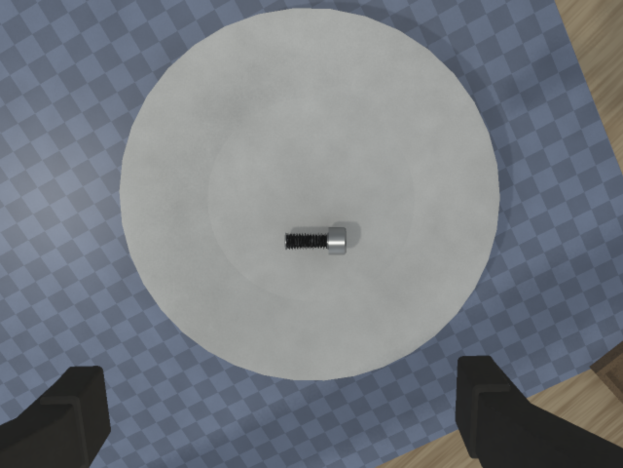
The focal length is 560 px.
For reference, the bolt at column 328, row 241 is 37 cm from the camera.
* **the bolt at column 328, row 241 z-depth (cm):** 37
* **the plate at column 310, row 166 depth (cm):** 37
